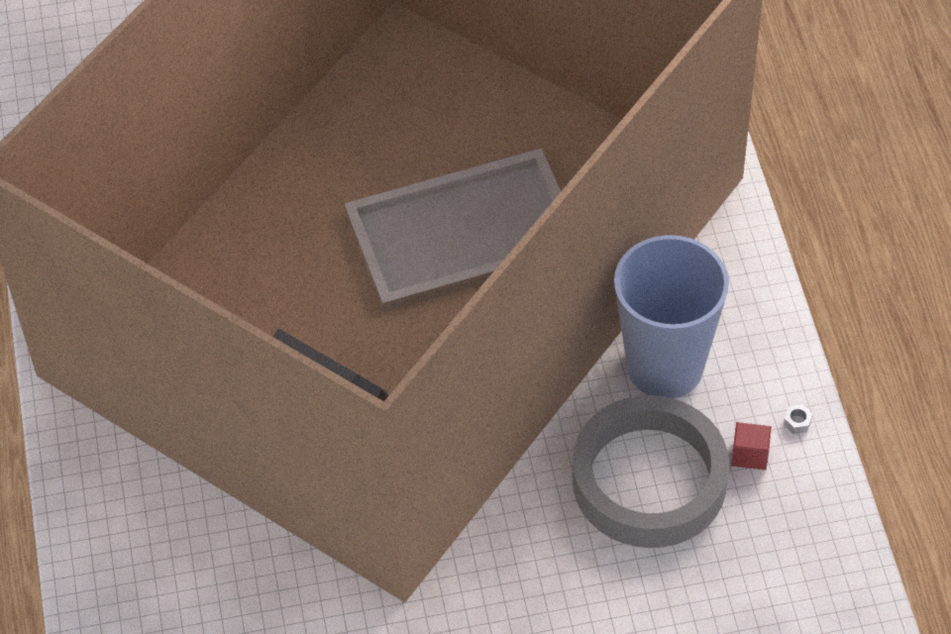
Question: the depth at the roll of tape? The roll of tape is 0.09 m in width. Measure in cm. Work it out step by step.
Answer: True span ≈ 9.0 cm, as given
Endpoints: (573, 471), (727, 471)
Span in the image = 727 - 573 = 154 px
Focal length ≈ 2430 px
Depth = focal length * true span / span in the image = 2430 * 9.0 / 154 = 142.0 cm
